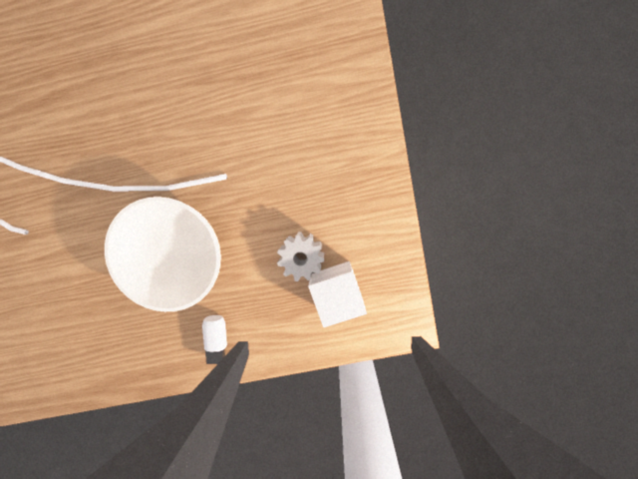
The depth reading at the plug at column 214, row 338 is 31.7 centimetres.
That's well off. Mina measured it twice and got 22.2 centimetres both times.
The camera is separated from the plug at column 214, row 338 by 22.2 centimetres.
